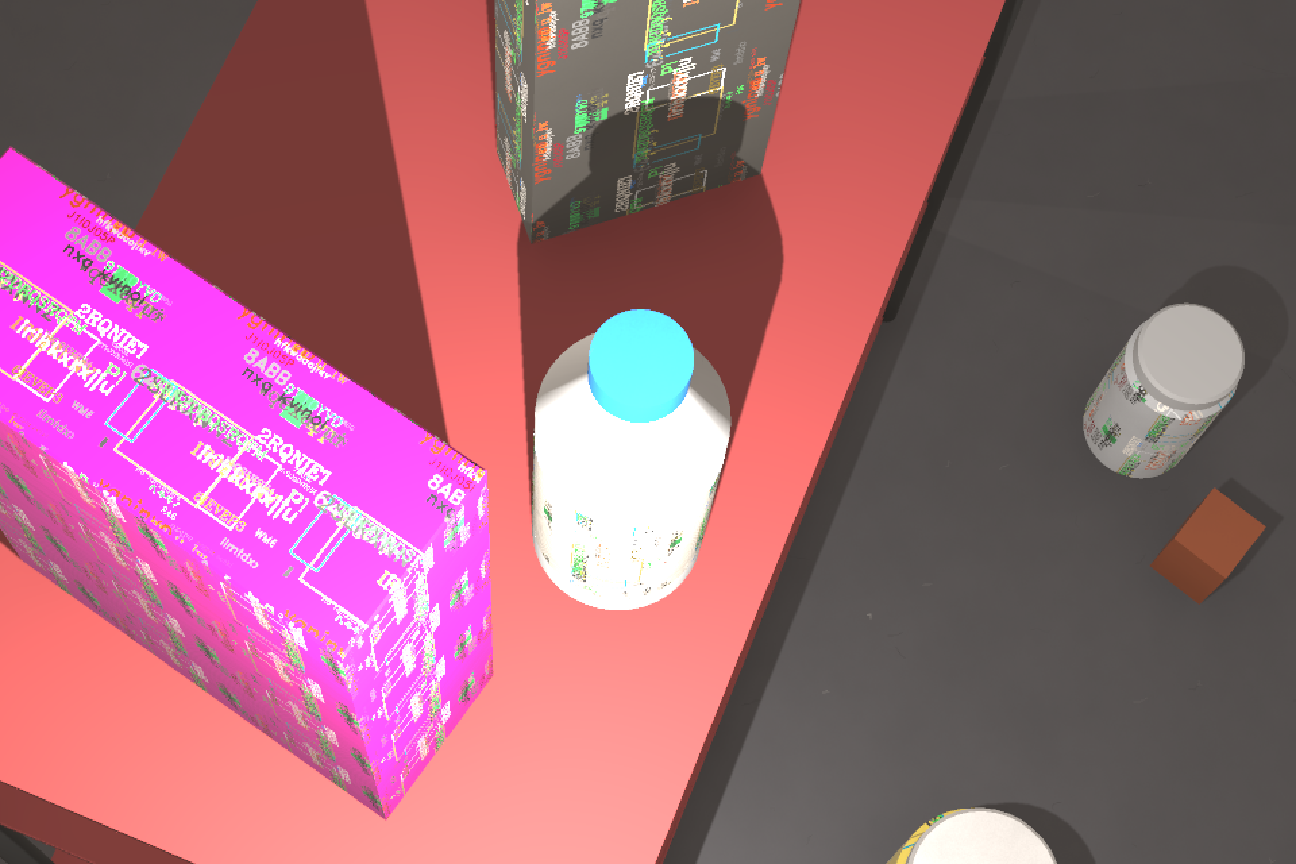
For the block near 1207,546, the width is 3.6 centimeters.
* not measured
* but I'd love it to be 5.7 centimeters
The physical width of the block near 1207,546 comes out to 3.6 centimeters.
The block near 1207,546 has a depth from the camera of 127.3 centimeters.
